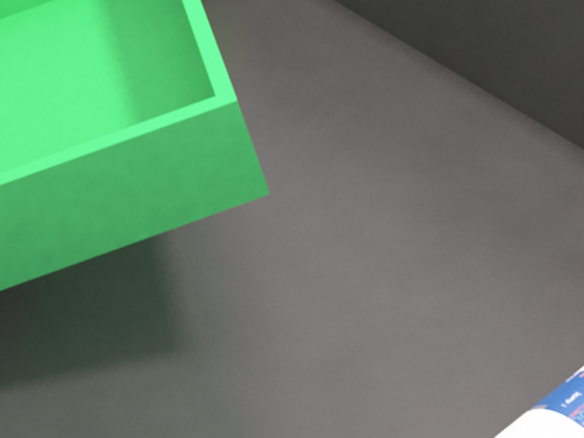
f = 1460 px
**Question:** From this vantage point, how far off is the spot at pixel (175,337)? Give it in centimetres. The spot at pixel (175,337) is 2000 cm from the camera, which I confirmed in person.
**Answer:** Roughly 62.2 cm. The 2000 cm figure must have the wrong number or unit.

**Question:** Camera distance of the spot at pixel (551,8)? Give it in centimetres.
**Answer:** 68 cm

